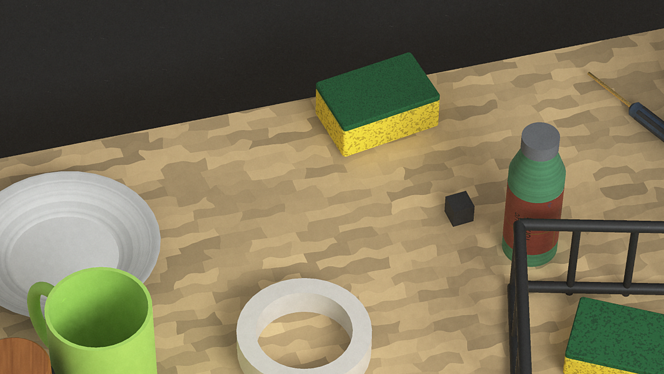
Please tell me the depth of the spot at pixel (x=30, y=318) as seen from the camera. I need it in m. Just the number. 1.91
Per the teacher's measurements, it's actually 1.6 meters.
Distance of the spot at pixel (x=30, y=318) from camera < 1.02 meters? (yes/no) no
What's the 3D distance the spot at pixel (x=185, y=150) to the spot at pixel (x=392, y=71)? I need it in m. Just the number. 0.16
